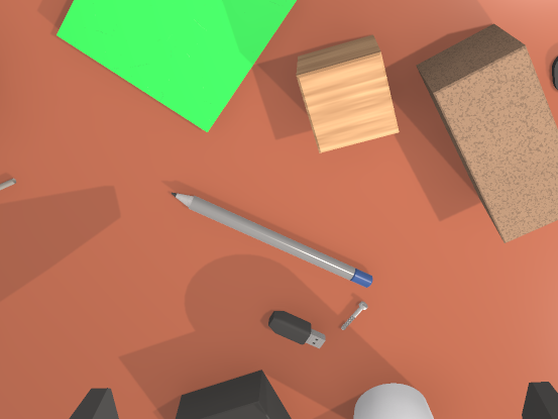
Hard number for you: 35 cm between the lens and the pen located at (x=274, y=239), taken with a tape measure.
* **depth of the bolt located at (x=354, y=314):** 38 cm
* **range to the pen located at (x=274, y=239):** 35 cm
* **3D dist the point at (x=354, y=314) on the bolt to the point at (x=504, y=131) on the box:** 16 cm
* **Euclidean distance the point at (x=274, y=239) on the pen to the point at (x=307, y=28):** 12 cm
